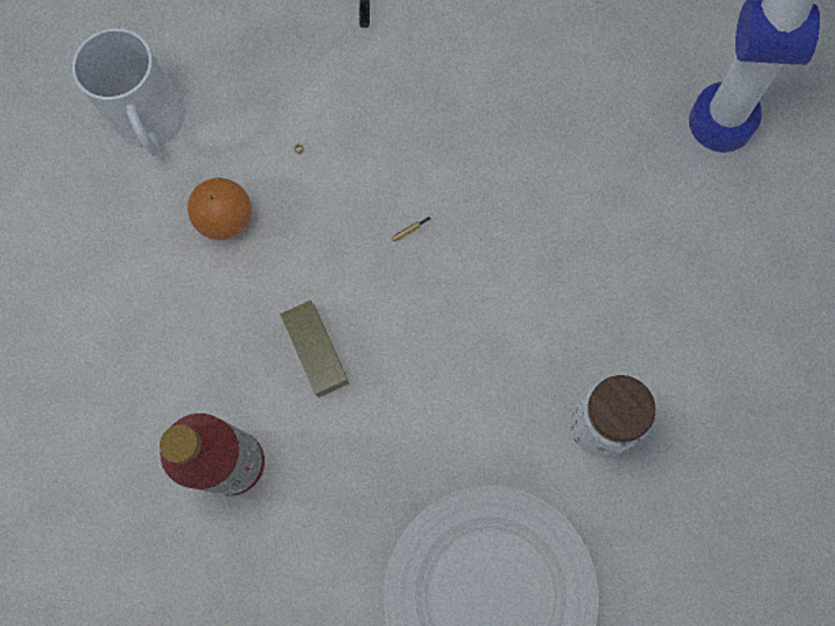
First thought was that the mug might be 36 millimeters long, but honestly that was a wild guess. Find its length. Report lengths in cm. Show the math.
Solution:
Depth: about 96.1 cm
Edge pixels: (89, 37), (173, 137)
Apparent span = sqrt((173 - 89)^2 + (137 - 37)^2) = 131 px
Focal length: about 920 px
Actual span = depth * apparent span / focal length = 96.1 * 131 / 920 = 13.7 cm
